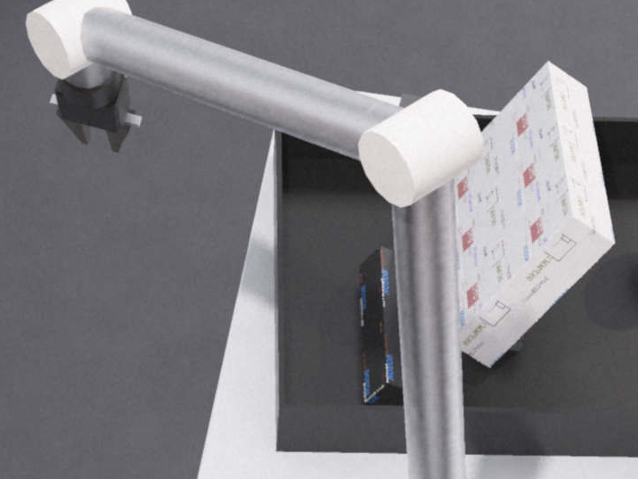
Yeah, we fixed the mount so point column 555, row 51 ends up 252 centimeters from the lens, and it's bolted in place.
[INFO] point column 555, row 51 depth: 252 centimeters
